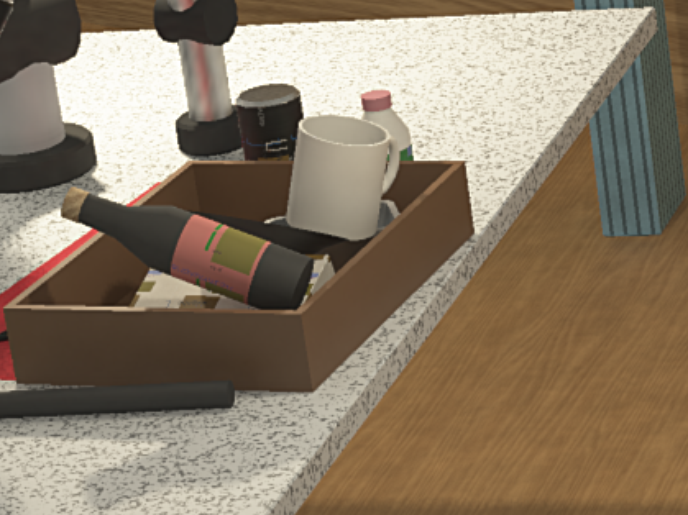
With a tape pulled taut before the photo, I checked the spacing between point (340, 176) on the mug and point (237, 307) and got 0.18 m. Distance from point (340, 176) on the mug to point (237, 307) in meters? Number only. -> 0.18
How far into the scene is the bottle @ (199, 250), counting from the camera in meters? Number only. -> 3.62
